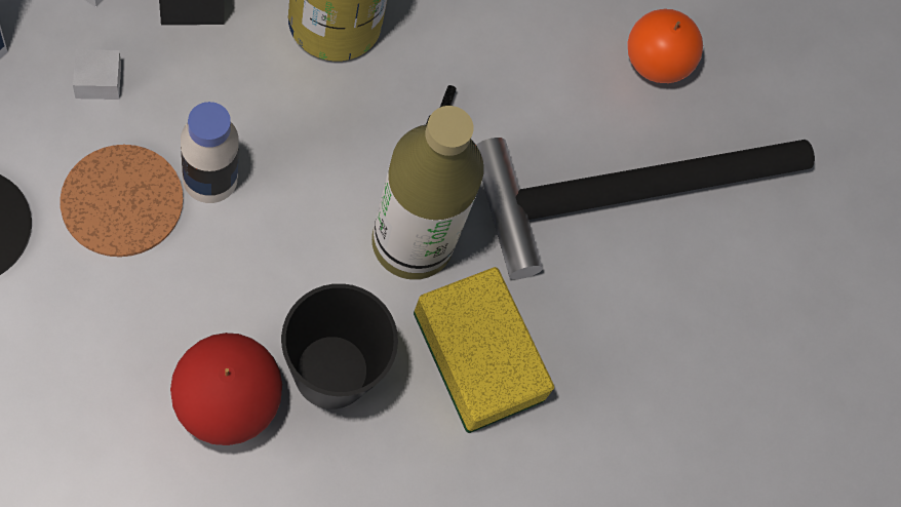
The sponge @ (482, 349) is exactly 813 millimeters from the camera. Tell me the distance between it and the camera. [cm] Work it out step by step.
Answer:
Depth ≈ 81.3 cm, as given
No estimate is needed, so the answer is 81.3 cm.
